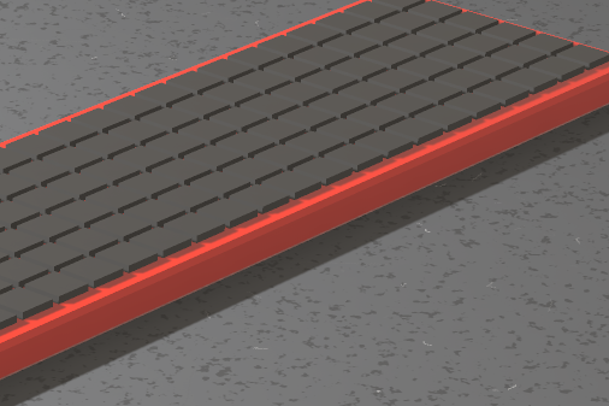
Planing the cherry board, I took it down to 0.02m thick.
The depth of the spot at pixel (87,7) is 1.9m.
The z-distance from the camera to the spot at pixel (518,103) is 1.8m.
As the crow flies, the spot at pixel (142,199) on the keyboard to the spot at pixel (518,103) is 0.2m.
